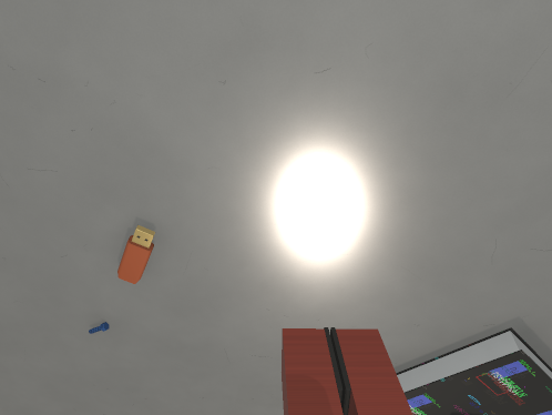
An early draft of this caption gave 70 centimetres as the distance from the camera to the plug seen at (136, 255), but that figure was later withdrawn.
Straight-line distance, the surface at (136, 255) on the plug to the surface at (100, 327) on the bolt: 10 centimetres.
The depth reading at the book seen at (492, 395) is 31 centimetres.
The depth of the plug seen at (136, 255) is 26 centimetres.
